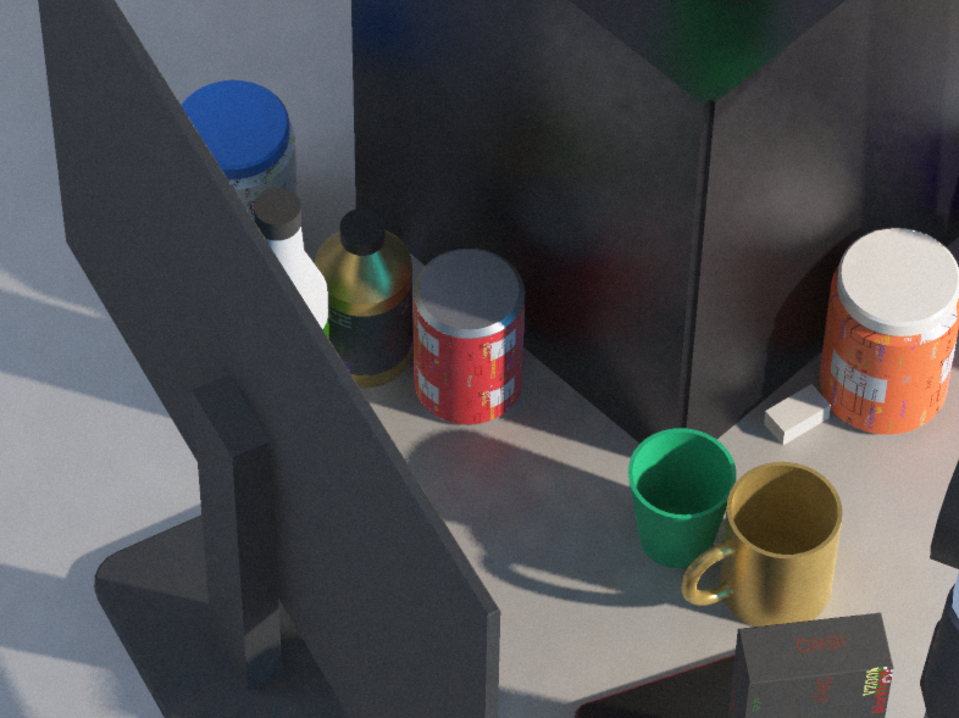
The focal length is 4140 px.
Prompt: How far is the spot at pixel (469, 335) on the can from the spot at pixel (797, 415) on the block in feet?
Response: 0.8 feet

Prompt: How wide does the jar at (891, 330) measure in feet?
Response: 0.3 feet

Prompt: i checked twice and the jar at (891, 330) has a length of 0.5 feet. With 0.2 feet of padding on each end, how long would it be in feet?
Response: 0.9 feet

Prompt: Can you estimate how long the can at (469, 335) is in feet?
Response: 0.4 feet

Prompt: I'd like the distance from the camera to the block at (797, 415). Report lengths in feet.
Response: 9.6 feet

